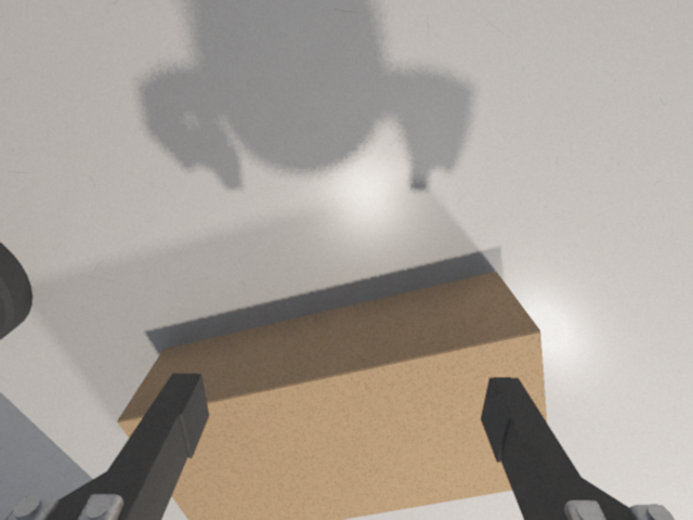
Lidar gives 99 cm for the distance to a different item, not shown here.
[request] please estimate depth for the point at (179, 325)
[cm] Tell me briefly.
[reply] 27.8 cm from the camera.
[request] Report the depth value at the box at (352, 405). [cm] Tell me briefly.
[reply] Roughly 22.2 cm from the viewpoint.
